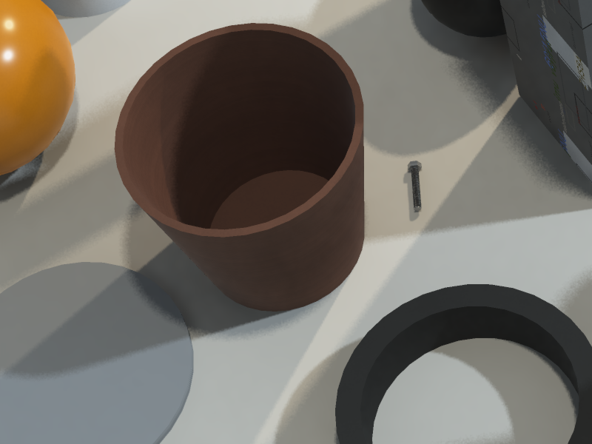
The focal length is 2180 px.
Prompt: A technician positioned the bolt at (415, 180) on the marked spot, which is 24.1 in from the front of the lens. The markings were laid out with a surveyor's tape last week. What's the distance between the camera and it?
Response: 24.1 in.

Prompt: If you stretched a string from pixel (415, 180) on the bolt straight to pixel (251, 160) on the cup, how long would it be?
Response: 1.8 in.

